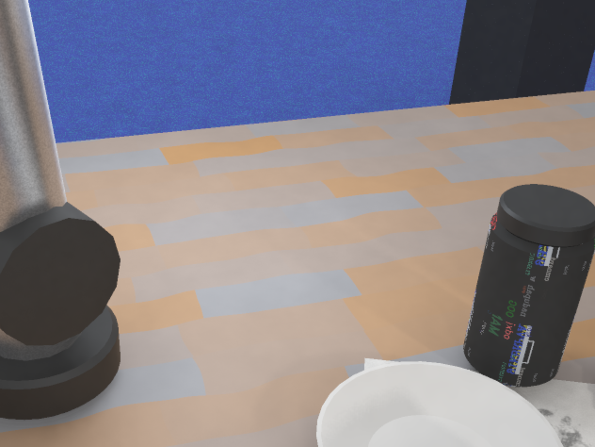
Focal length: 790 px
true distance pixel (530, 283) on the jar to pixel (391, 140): 458 millimeters
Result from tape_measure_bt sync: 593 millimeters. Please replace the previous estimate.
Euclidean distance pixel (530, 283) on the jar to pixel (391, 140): 593 millimeters
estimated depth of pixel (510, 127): 1333 millimeters
